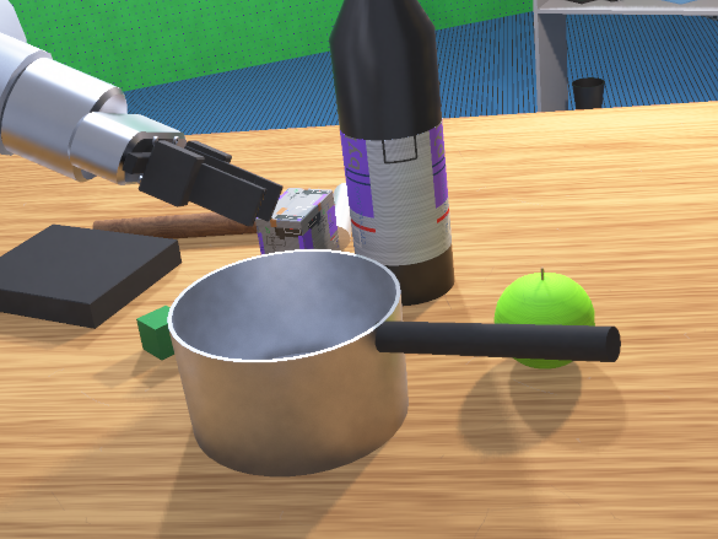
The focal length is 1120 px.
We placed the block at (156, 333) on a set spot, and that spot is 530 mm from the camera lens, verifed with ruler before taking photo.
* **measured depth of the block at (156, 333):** 530 mm
